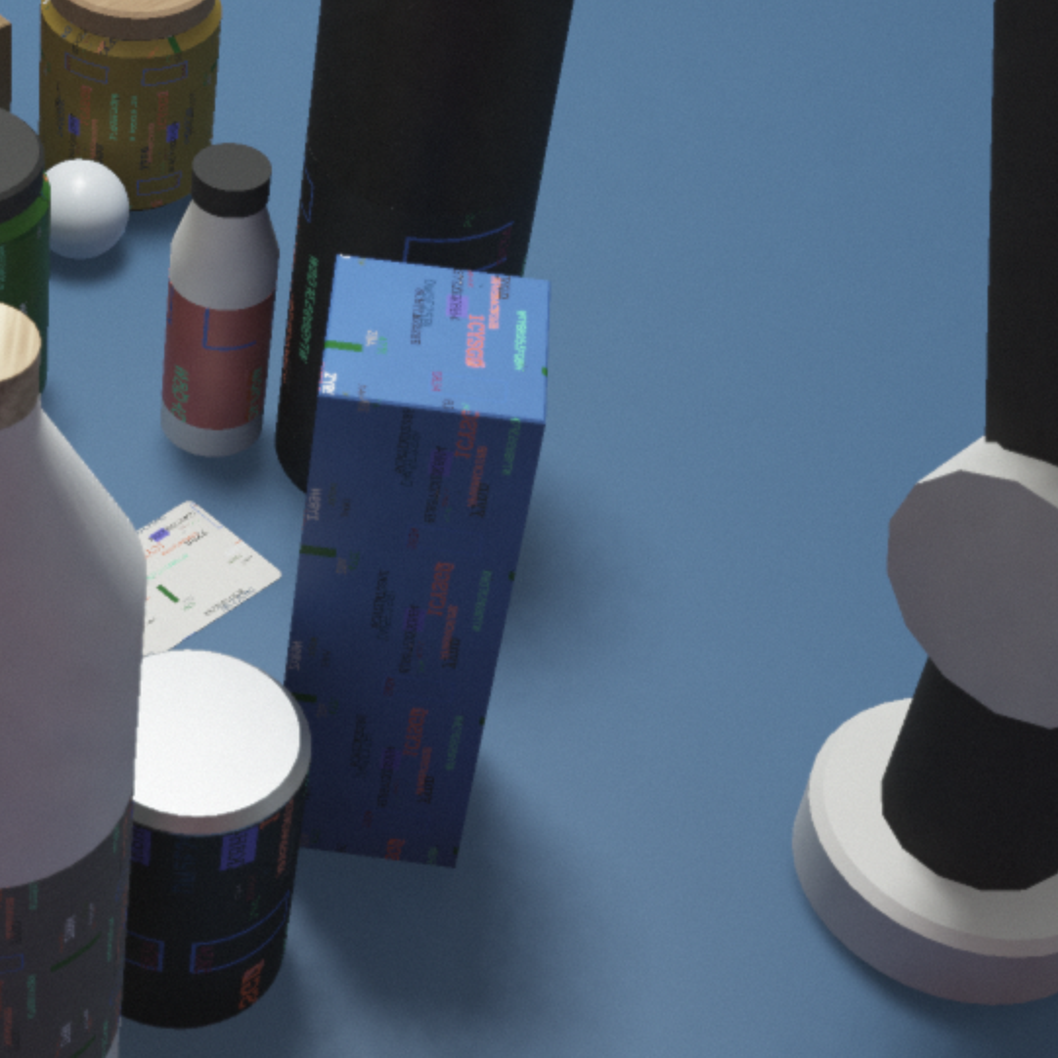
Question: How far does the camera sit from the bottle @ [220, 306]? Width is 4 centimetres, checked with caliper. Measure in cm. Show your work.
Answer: Actual size ≈ 4.0 cm (your figure)
Endpoints: (169, 296), (274, 303)
Apparent size = sqrt((274 - 169)^2 + (303 - 296)^2) = 105 px
Focal length ≈ 2540 px
Depth = focal length * actual size / apparent size = 2540 * 4.0 / 105 = 96.8 cm
